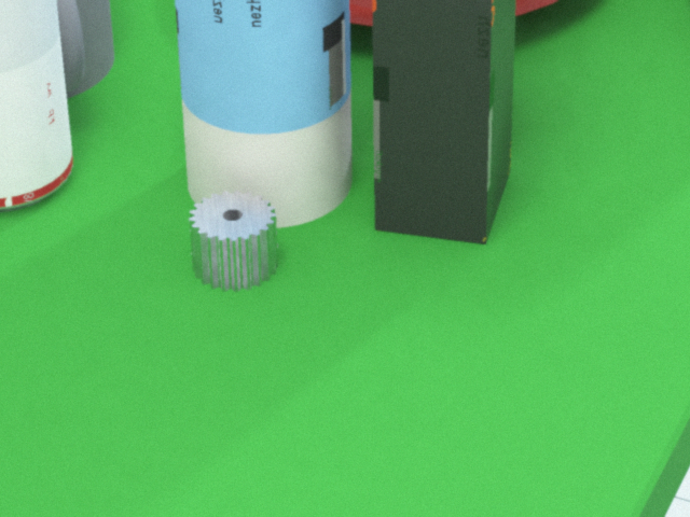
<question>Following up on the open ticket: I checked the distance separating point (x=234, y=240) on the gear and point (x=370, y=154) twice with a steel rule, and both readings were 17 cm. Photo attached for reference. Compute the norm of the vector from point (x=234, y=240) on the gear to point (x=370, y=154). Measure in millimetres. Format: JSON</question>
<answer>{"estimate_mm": 170}</answer>
